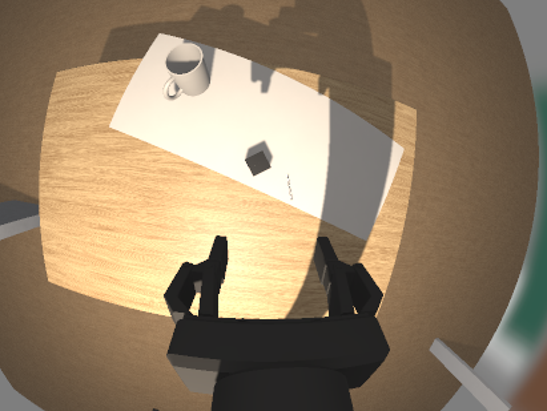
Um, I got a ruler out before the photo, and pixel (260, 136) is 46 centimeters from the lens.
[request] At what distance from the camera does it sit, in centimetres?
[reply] The depth is 46 centimeters.
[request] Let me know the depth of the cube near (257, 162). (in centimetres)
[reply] Depth: 43 centimeters.
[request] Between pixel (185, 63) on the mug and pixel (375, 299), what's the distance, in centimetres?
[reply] It comes to 49.6 centimeters.
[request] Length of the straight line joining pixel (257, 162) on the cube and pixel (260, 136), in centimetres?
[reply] 7 centimeters
